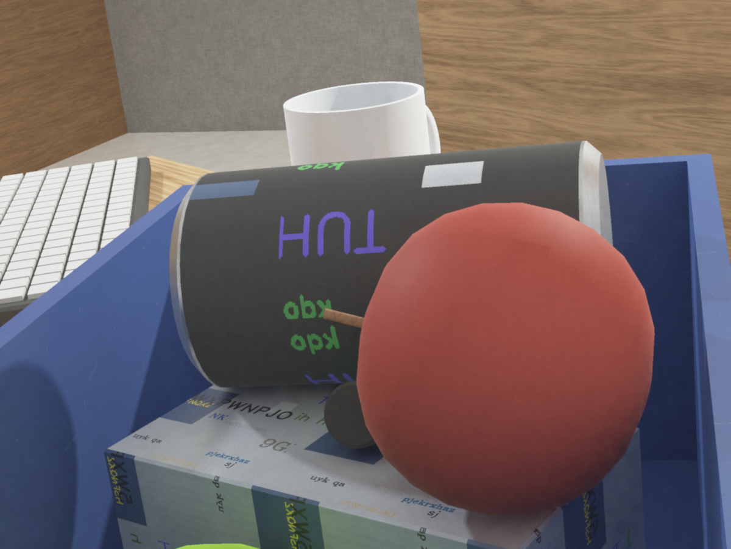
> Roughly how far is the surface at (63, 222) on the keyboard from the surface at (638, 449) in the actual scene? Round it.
Approximately 61 centimetres.
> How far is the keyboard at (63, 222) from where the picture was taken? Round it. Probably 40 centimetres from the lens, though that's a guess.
Around 86 centimetres.
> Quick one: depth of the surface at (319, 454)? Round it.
Roughly 33 centimetres.
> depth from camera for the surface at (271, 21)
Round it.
The depth is 453 centimetres.
